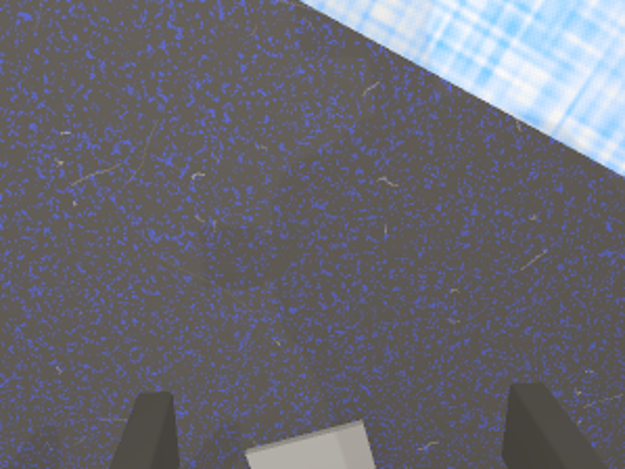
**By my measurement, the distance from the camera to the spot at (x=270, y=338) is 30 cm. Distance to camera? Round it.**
30 cm

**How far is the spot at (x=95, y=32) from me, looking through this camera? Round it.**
25 cm

